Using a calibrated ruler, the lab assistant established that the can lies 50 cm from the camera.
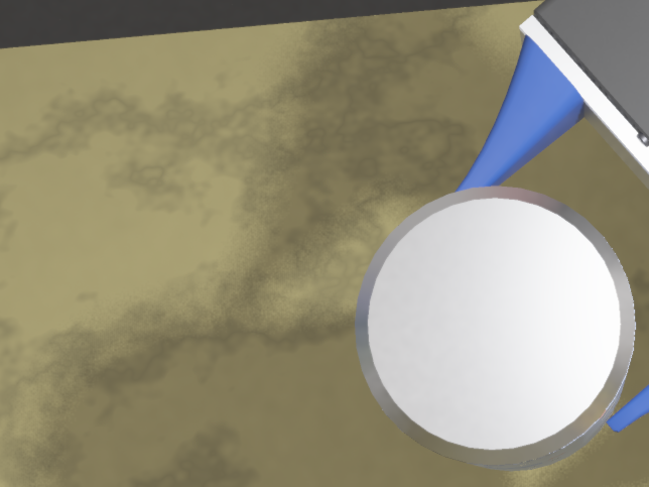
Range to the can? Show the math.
Distance = 50.0 cm (given)
So the depth is 50.0 cm.
